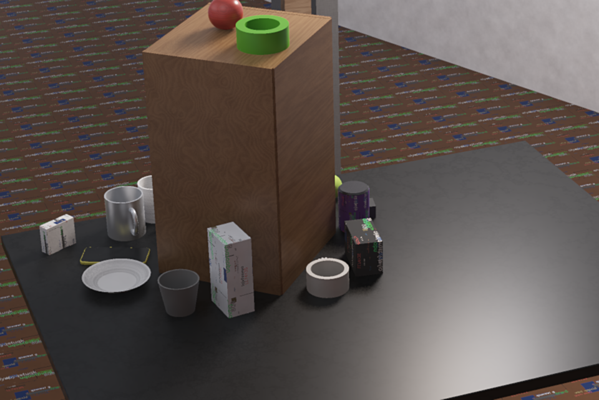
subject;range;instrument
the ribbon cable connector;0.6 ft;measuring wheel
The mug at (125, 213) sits 12.4 ft from the camera.
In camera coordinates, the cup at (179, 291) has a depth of 11.3 ft.
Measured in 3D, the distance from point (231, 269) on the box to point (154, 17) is 13 ft.
